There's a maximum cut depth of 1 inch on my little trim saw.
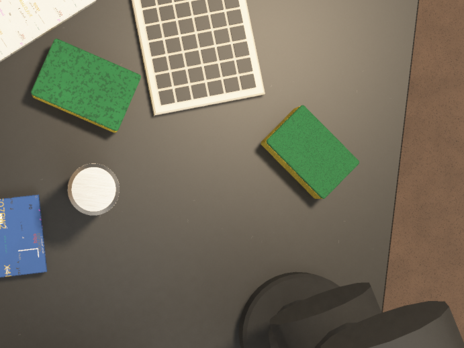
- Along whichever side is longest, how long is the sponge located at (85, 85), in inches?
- Approximately 4.2 inches
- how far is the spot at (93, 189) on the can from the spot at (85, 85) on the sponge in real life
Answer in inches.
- Approximately 5.9 inches
